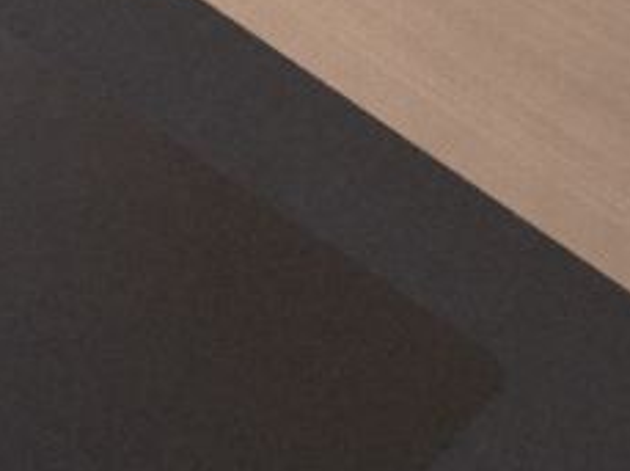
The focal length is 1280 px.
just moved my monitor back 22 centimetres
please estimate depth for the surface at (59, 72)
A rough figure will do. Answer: 46 centimetres
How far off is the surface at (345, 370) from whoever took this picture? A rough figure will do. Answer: 37 centimetres
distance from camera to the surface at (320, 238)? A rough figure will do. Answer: 43 centimetres
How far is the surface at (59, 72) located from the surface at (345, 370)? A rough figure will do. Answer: 16 centimetres
